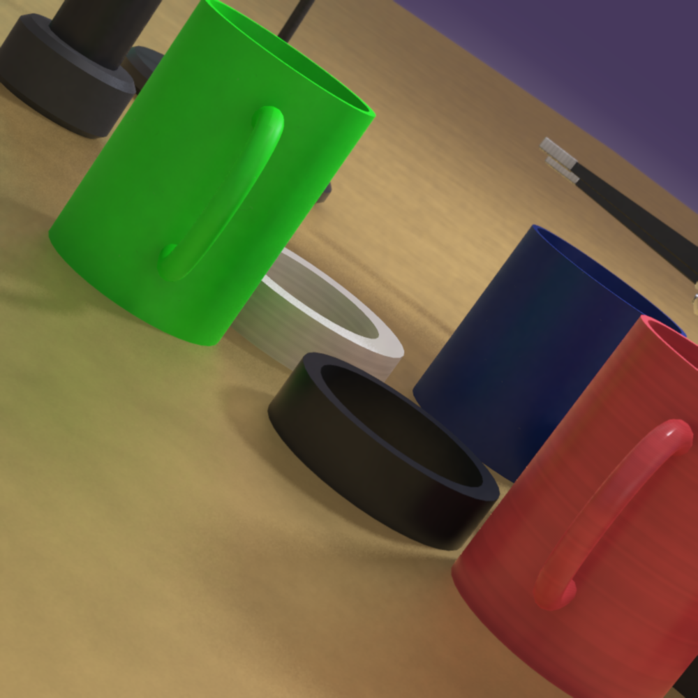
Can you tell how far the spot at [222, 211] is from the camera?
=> Somewhere near 23.9 inches.
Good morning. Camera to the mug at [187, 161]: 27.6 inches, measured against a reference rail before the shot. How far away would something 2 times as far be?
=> That would be 55.2 inches.
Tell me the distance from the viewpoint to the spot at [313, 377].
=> The depth is 27.4 inches.
